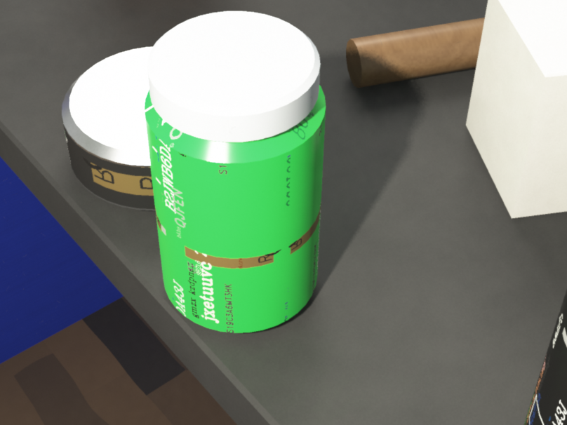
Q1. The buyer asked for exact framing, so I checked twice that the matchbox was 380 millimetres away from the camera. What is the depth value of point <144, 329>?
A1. 1280 millimetres

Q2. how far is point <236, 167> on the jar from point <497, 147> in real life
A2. 167 millimetres

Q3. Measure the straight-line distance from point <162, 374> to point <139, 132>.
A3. 834 millimetres

